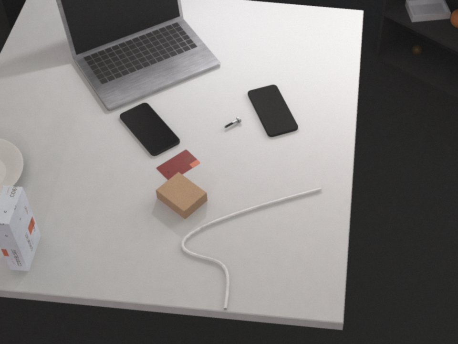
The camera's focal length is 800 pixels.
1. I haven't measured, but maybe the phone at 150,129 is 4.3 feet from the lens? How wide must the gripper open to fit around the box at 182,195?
about 0.3 feet
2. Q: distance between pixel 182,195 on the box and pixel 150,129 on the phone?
about 0.8 feet
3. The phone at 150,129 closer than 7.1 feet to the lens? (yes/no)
yes
